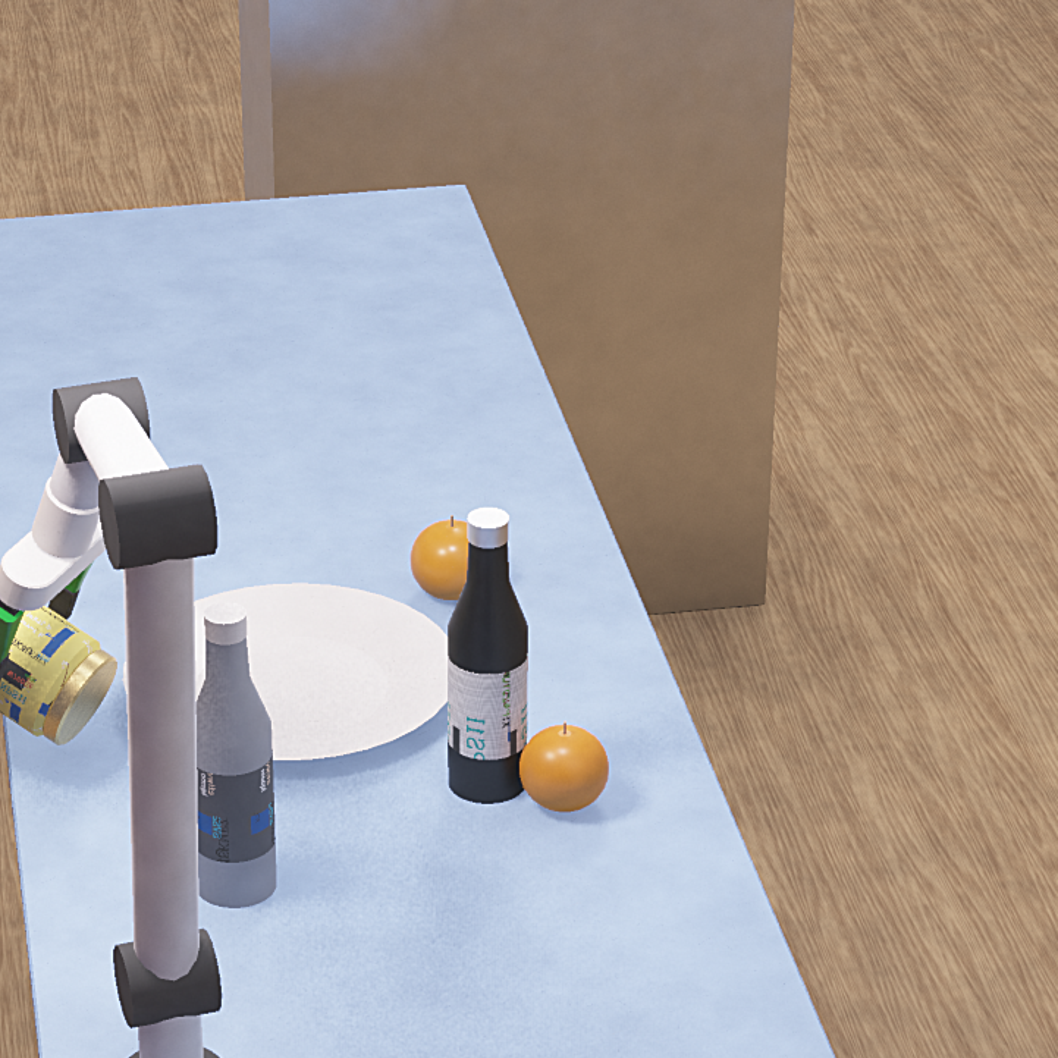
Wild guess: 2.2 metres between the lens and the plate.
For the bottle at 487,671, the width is 0.06 metres.
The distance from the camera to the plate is 2.83 metres.
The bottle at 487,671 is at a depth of 2.6 metres.
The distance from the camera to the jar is 2.63 metres.
